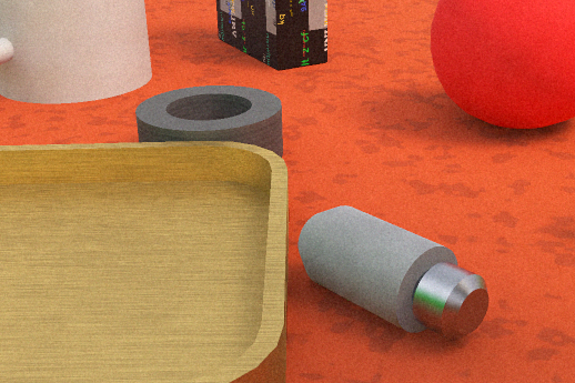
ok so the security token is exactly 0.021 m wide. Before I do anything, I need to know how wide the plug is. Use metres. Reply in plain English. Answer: That'd be about 0.022 m.
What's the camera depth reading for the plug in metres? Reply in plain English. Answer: About 0.209 m.
